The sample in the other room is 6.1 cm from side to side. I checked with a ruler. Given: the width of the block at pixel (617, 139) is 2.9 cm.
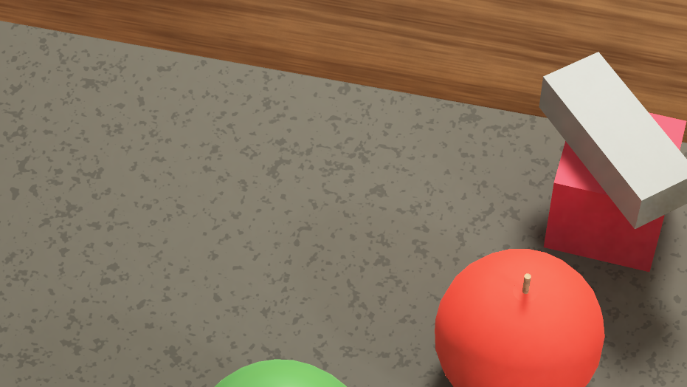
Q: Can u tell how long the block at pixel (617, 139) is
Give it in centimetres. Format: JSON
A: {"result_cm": 6.6}
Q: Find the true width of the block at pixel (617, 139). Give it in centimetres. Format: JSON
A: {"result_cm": 2.9}
